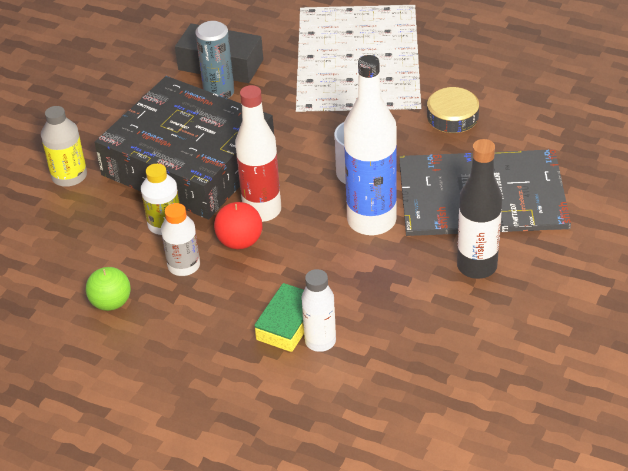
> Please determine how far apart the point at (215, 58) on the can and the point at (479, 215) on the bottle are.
0.58 meters
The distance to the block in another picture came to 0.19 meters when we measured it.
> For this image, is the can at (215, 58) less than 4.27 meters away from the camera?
Yes
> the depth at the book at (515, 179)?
2.12 meters
